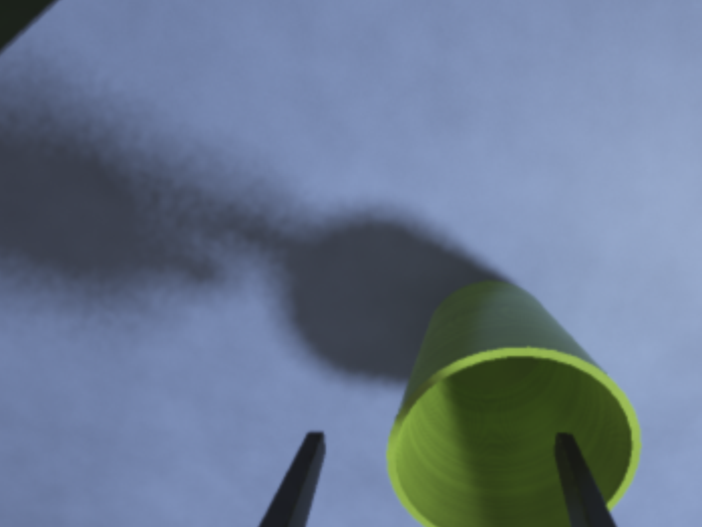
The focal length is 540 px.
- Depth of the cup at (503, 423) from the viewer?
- 241 millimetres.
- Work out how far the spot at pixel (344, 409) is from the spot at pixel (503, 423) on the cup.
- 84 millimetres.
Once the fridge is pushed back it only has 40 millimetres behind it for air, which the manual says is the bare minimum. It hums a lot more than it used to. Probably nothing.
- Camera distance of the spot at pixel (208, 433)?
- 299 millimetres.
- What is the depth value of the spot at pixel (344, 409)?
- 283 millimetres.
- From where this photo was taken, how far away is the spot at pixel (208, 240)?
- 261 millimetres.
